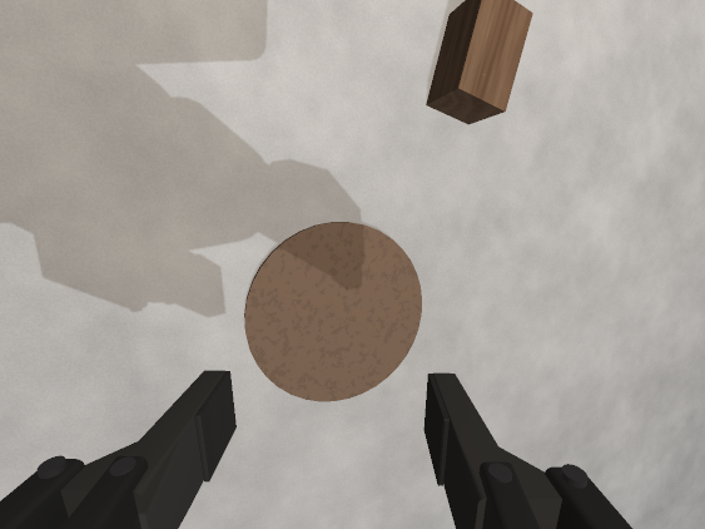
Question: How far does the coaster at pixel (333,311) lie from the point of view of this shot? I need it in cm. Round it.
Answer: 18 cm.

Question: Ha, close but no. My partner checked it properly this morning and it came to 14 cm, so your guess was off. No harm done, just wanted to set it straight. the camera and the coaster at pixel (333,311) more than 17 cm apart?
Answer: No.

